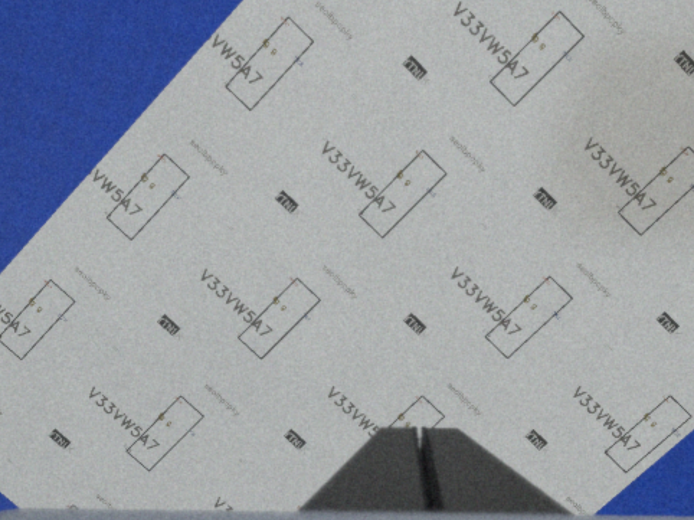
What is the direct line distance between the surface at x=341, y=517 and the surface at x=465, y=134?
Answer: Approximately 0.173 meters.
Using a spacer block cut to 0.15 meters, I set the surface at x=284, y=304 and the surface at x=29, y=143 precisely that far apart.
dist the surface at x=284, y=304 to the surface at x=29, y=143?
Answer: It's 0.15 meters.
